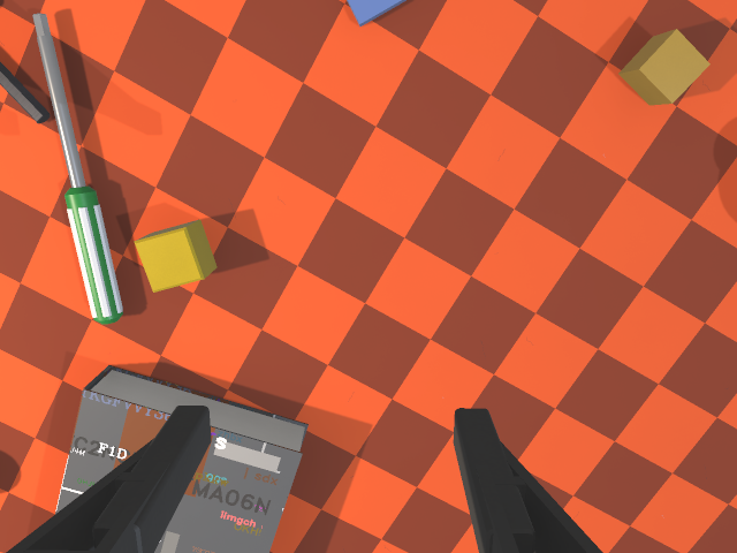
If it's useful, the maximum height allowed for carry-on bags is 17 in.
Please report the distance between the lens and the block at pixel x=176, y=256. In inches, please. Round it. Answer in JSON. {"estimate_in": 11}
